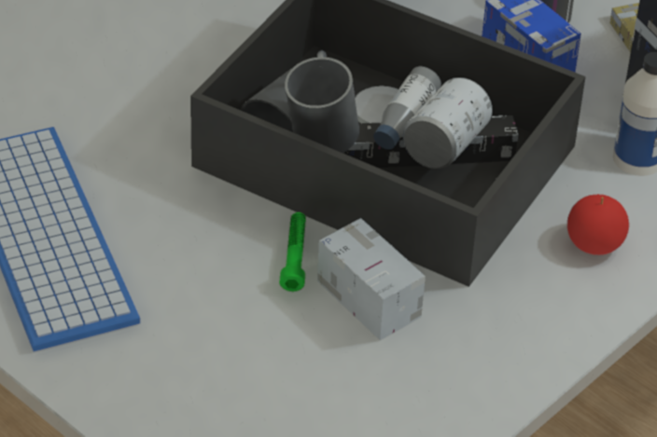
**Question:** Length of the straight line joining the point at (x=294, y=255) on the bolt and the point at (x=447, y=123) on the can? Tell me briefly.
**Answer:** About 25 centimetres.

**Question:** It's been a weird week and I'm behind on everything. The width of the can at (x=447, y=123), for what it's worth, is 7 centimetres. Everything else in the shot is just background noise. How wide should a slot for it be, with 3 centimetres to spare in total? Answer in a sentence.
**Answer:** It works out to 10 centimetres.

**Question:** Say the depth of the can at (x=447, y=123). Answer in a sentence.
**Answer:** The depth is 249 centimetres.

